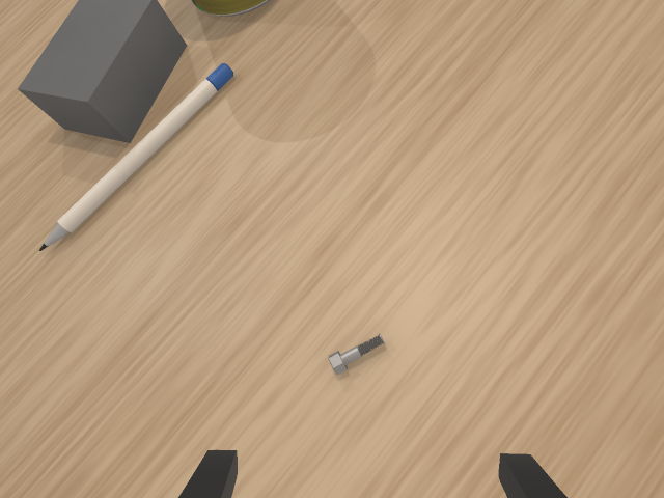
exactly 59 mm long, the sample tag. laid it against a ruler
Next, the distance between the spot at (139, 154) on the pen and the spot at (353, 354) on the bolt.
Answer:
around 167 mm
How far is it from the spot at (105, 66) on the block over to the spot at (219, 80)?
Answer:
around 60 mm
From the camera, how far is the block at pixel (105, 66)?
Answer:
around 273 mm
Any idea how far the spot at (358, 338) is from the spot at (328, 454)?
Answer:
around 47 mm
